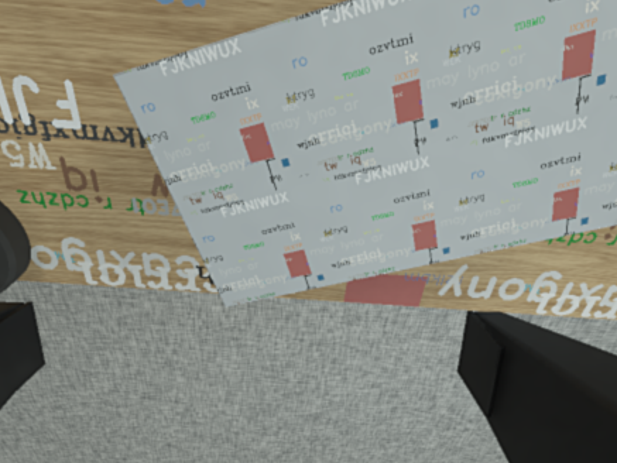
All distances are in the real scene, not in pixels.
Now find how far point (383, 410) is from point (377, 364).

Approx. 10.3 inches.

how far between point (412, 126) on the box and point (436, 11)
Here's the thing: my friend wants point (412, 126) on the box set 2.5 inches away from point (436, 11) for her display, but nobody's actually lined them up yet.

Approx. 1.5 inches.

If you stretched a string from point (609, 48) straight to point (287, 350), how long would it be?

Approx. 51.4 inches.

